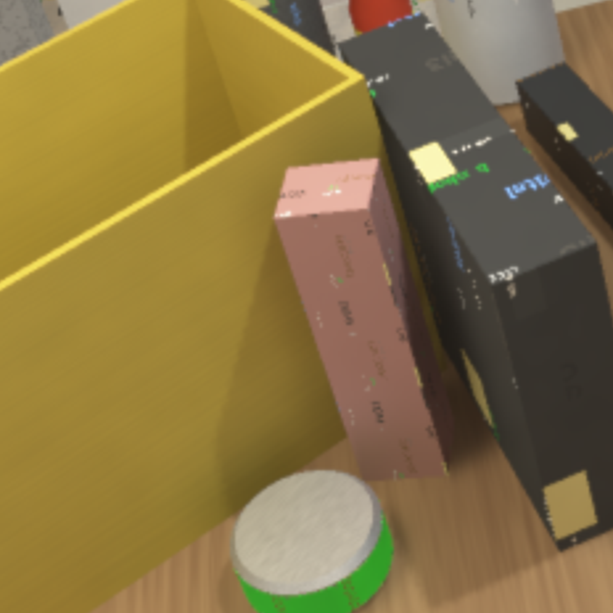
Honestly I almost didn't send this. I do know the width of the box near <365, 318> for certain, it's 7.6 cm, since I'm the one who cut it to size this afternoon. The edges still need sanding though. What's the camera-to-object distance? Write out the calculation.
Real size = 7.6 cm (as stated)
Opposite edges: (314, 337), (418, 307)
Size in the image = sqrt((418 - 314)**2 + (337 - 307)**2) = 108 px
Focal length ~ 1700 px
Distance = focal length * real size / size in the image = 1700 * 7.6 / 108 = 119.6 cm
